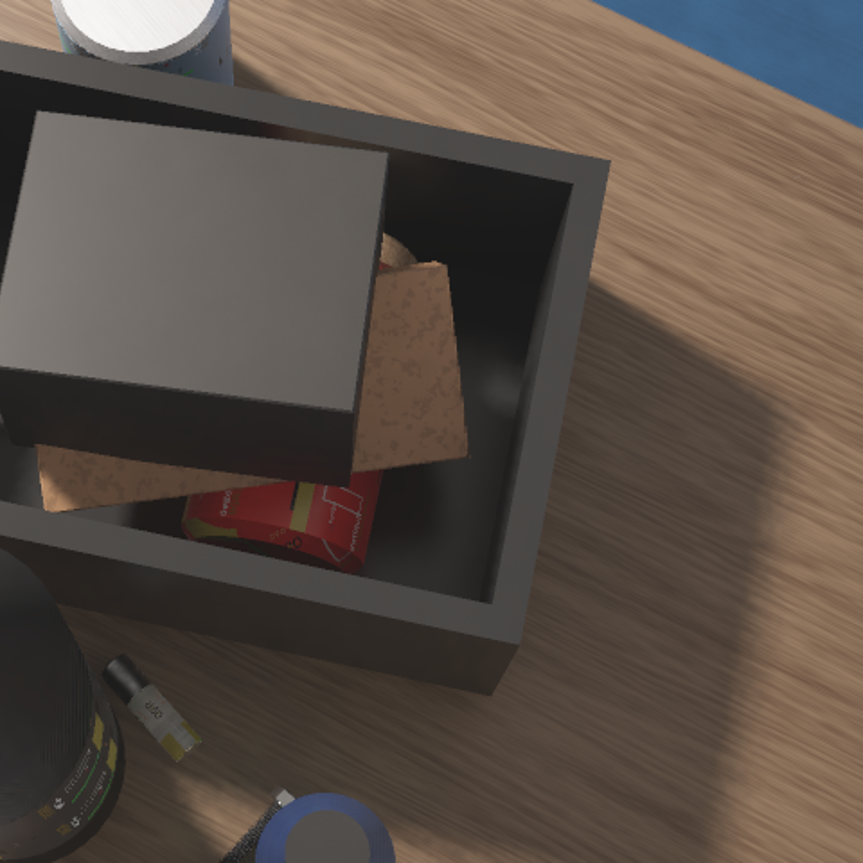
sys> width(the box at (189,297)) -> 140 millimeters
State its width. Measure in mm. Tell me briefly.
The box at (189,297) has a width of 140 millimeters.
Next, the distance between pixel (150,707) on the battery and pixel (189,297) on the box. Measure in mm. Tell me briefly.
Between pixel (150,707) on the battery and pixel (189,297) on the box, the distance is 206 millimeters.
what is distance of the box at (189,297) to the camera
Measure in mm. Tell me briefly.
Measured from the camera, the box at (189,297) is 804 millimeters away.
